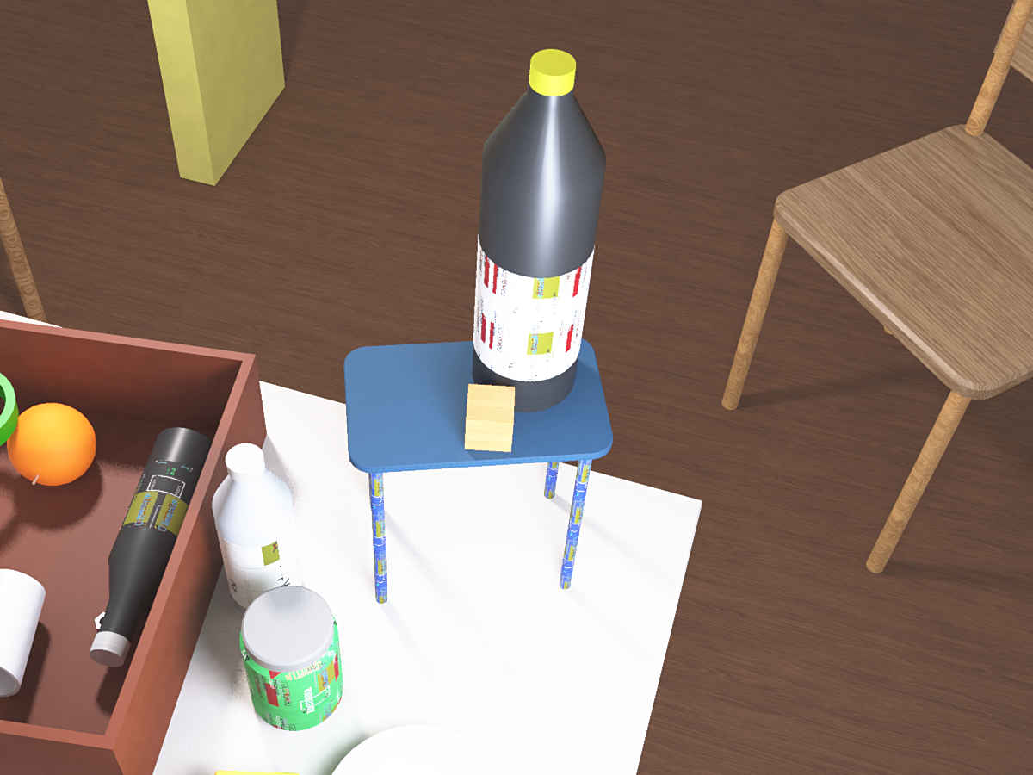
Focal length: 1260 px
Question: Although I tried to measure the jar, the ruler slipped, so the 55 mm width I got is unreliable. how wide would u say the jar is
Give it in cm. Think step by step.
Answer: Depth: about 101.9 cm
Edge pixels: (244, 664), (339, 652)
Apparent size = sqrt((339 - 244)^2 + (664 - 652)^2) = 96 px
Actual size = depth * apparent size / focal length = 101.9 * 96 / 1260 = 7.8 cm
